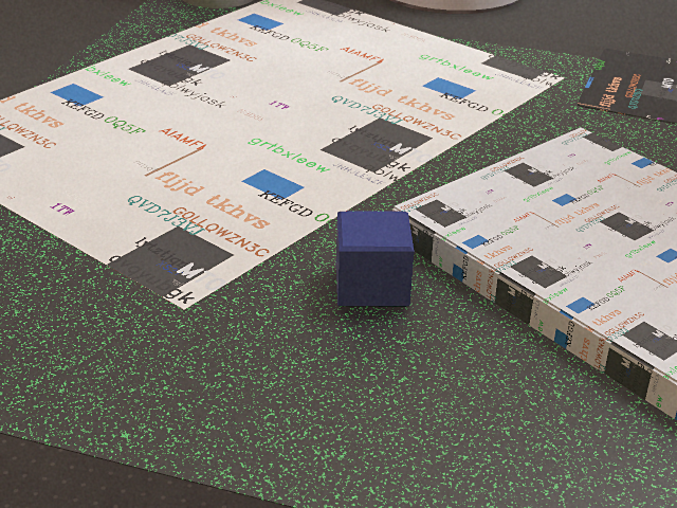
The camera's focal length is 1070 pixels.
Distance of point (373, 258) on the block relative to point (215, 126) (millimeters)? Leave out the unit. 175
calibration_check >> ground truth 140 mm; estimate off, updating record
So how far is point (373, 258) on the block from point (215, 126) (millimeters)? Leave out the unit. 140
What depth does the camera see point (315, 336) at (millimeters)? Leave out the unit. 330
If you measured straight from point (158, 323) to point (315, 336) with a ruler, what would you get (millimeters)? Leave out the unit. 49
